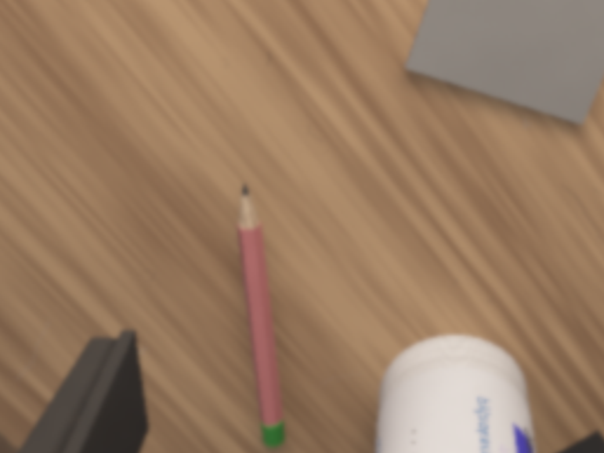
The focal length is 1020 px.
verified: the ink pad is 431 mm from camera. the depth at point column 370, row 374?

Around 322 mm.

